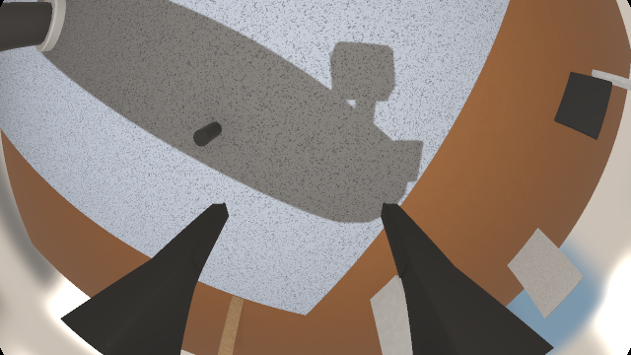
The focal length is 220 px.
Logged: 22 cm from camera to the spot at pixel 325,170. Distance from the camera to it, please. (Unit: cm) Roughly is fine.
22 cm
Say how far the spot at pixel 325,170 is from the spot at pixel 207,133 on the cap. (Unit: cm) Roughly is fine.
12 cm
